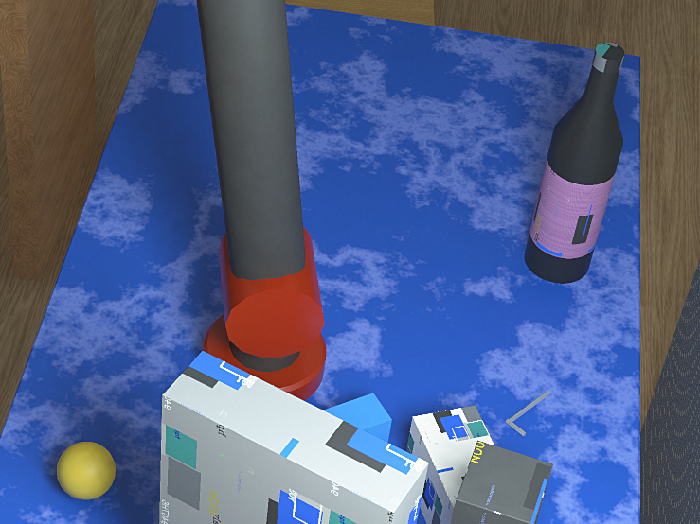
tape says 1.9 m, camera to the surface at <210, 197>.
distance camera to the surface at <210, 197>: 1.9 m
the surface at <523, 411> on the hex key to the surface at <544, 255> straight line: 0.2 m
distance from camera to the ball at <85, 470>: 1.5 m
